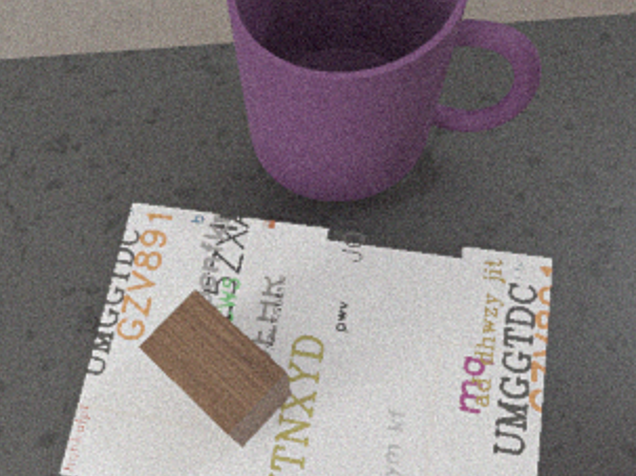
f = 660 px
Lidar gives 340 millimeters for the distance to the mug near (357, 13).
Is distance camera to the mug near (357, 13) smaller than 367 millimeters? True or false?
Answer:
true
